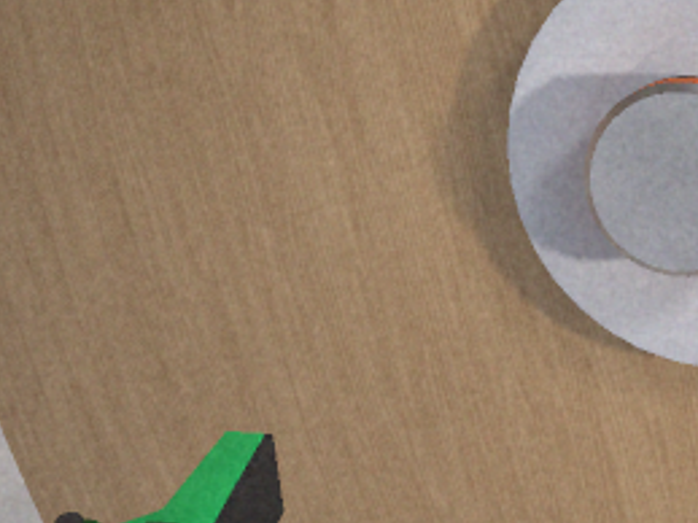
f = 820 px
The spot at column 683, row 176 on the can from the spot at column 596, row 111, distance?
0.061 m.

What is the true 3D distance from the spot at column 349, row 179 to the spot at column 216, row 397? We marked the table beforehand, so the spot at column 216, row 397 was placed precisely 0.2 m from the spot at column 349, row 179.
0.2 m.

